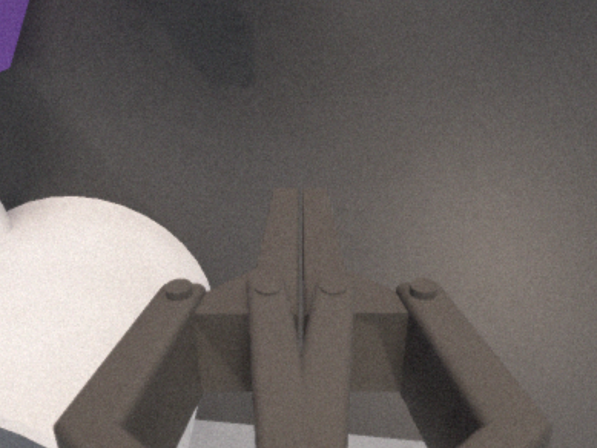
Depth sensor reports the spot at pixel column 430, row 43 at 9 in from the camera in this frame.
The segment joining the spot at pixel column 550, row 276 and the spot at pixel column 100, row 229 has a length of 8 in.
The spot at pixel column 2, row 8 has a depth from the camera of 8 in.
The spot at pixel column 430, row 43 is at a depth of 9 in.
